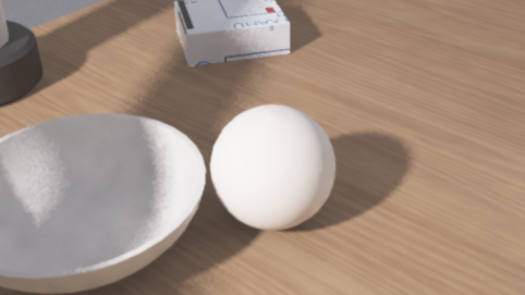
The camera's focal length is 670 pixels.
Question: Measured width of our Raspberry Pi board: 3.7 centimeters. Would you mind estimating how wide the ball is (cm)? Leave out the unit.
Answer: 6.4

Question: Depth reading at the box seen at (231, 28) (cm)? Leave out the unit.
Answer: 51.8

